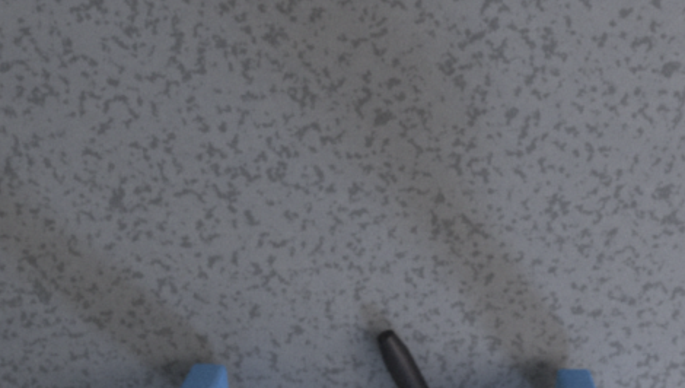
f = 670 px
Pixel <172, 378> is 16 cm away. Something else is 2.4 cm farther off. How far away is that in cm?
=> 18.4
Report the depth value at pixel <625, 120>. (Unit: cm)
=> 12.8
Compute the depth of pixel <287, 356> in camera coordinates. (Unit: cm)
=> 15.5
